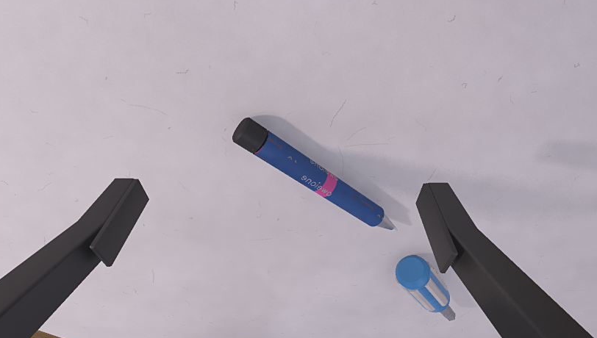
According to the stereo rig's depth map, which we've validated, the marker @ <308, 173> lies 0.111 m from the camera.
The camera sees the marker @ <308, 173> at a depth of 0.111 m.
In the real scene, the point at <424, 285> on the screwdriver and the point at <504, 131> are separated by 0.089 m, point to point.
